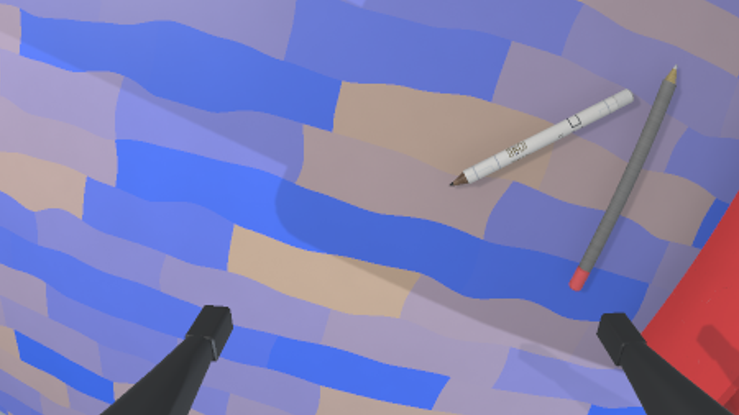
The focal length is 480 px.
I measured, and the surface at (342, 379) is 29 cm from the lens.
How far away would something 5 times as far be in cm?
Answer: 145
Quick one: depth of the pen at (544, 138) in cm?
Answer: 21.9
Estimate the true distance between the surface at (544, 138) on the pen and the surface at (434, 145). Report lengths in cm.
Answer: 5.4
